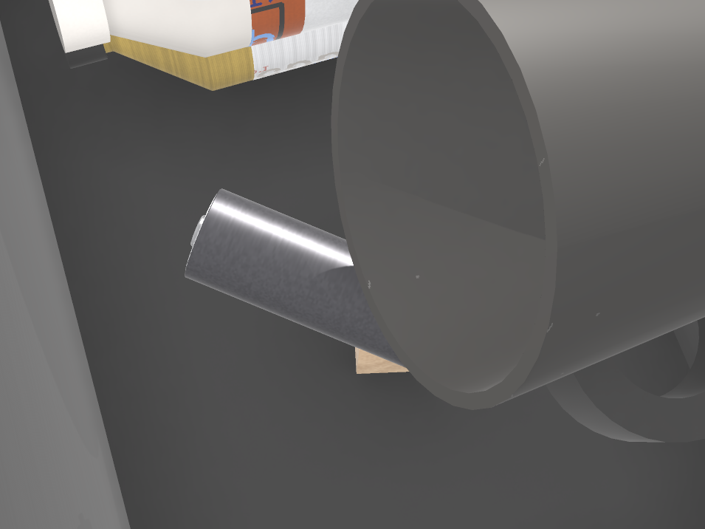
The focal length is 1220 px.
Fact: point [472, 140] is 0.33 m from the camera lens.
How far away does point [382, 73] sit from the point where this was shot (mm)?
311

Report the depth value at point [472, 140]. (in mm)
330

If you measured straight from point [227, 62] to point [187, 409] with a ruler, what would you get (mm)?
149

